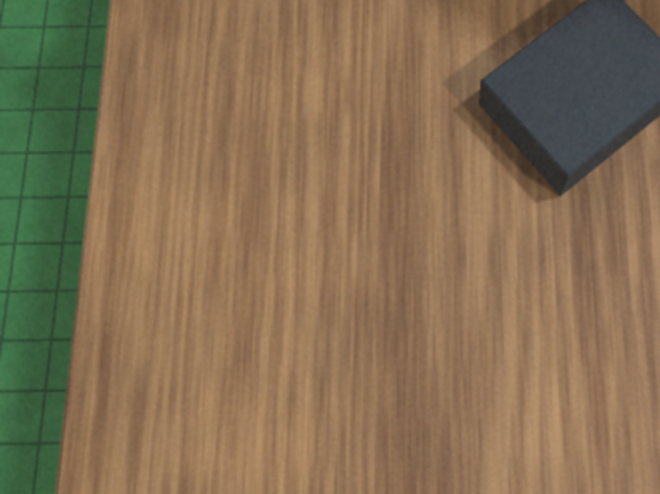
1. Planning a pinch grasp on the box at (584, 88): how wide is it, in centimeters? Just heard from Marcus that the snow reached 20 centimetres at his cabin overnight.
6.6 cm.
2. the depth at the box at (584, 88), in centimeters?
34.9 cm.
